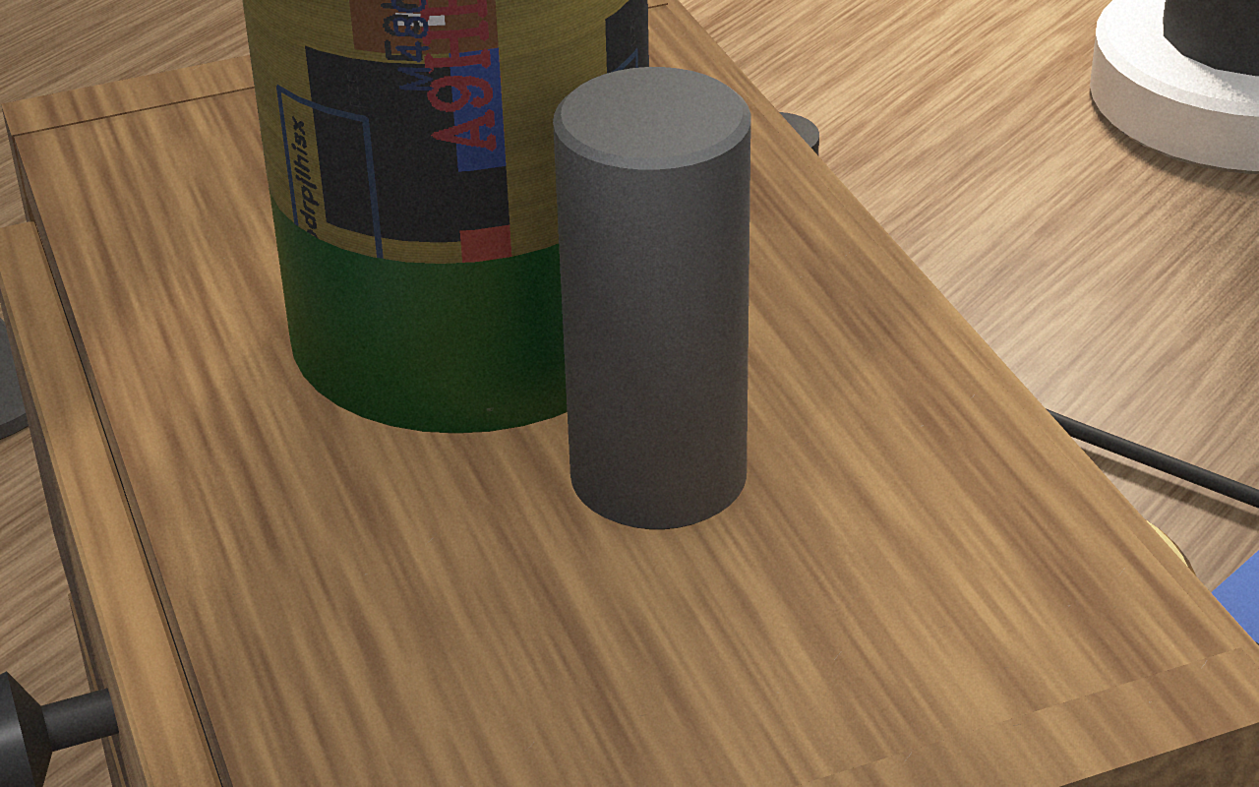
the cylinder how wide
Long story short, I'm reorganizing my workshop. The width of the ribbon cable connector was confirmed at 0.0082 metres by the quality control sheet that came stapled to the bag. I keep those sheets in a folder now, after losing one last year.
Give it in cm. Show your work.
Distance from the camera ≈ 39.4 cm
Edges: (562, 298), (748, 298)
Span in the image = 748 − 562 = 186 px
Focal length ≈ 2250 px
True span = distance from the camera × span in the image / focal length = 39.4 × 186 / 2250 = 3.3 cm
